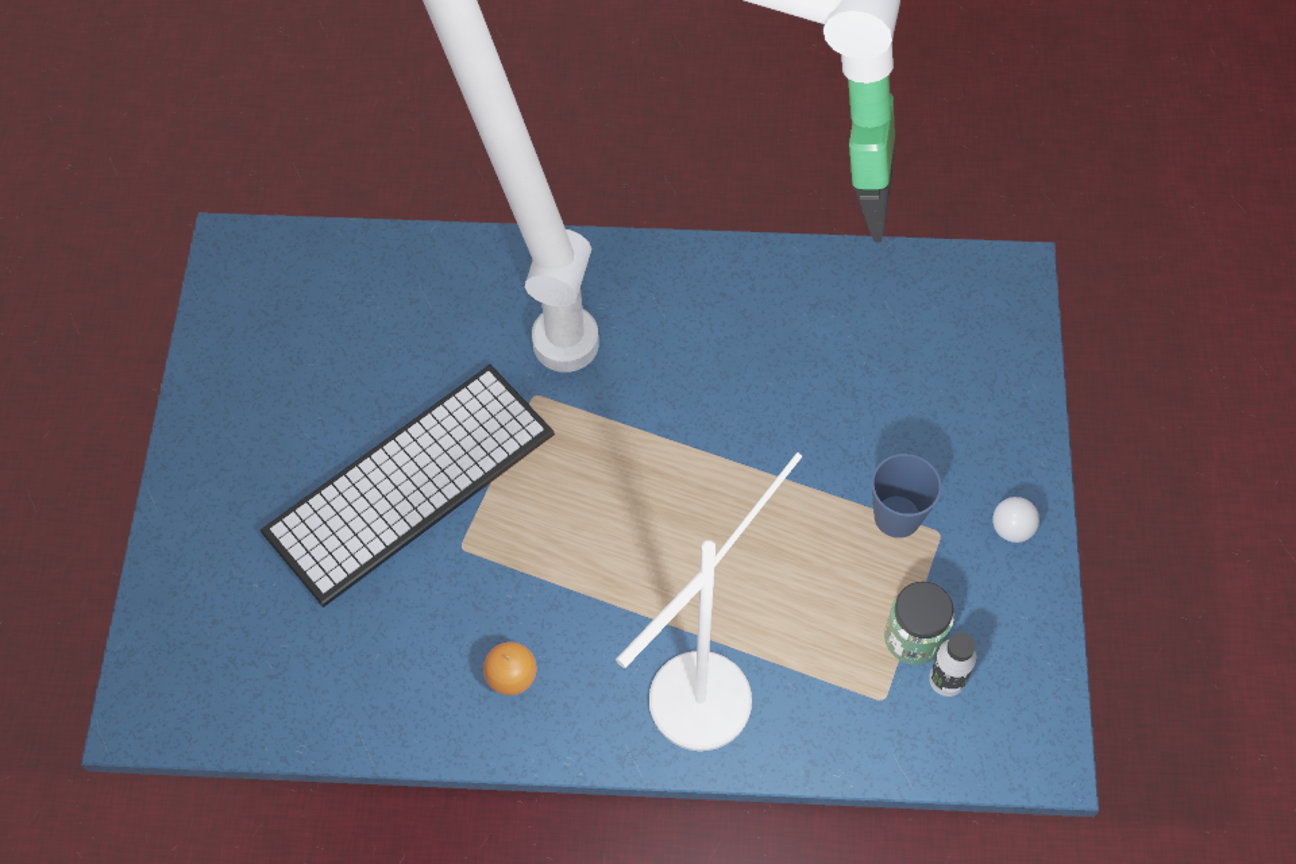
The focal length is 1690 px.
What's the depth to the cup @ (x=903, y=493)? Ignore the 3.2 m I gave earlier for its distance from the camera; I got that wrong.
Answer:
Roughly 2.08 m.
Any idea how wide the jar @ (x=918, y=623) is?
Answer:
Looks like 0.07 m.
